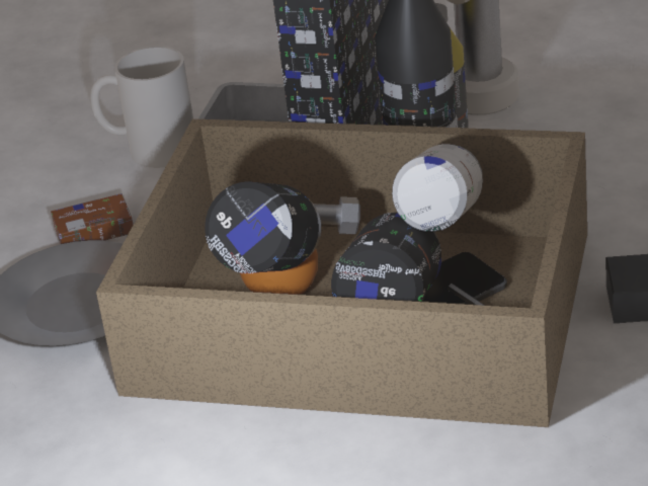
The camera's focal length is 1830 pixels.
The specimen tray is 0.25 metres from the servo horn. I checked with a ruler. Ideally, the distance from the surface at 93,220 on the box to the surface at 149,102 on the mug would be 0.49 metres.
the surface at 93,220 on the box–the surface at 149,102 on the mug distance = 0.15 metres.
